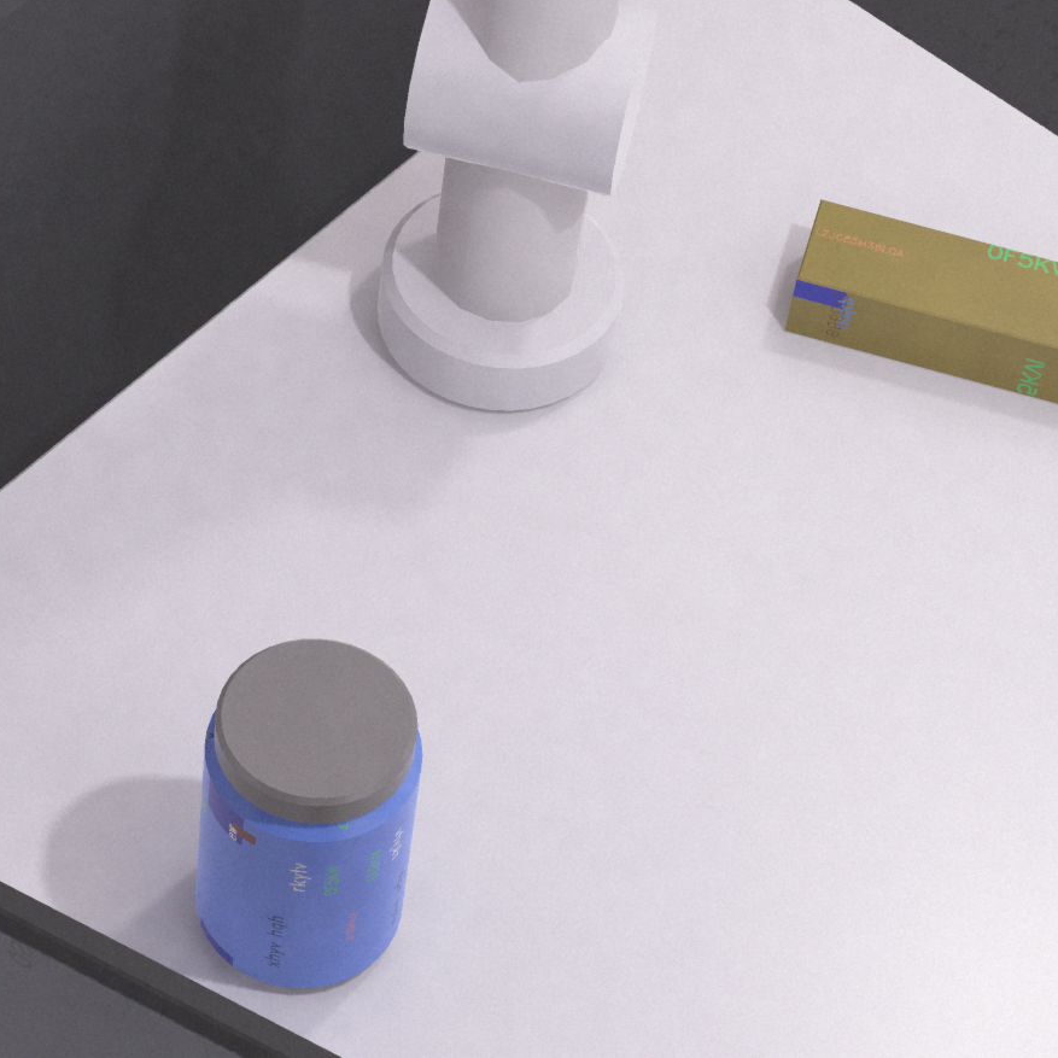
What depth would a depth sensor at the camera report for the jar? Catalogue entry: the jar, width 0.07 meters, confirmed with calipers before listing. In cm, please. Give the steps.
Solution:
Real size = 7.0 cm (as stated)
Edges: (202, 800), (413, 826)
Size in pixels = sqrt((413 - 202)^2 + (826 - 800)^2) = 213 px
Focal length ≈ 4150 px
Depth = focal length * real size / size in pixels = 4150 * 7.0 / 213 = 136.4 cm
